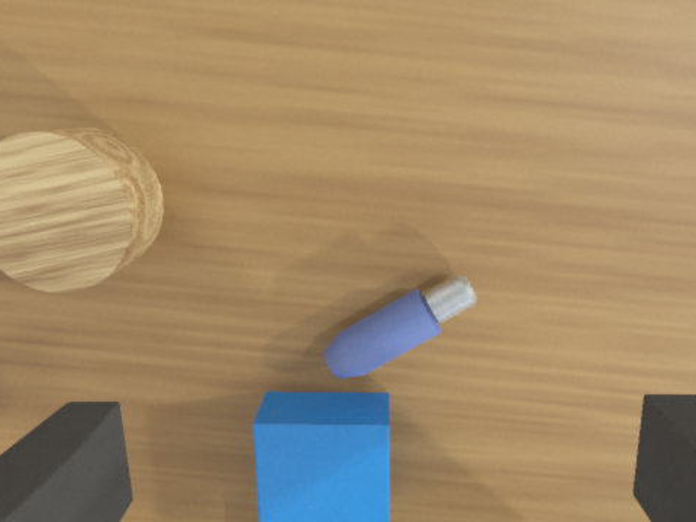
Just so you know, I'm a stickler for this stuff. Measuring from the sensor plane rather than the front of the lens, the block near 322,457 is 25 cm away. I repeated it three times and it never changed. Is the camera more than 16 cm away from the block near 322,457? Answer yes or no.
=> yes
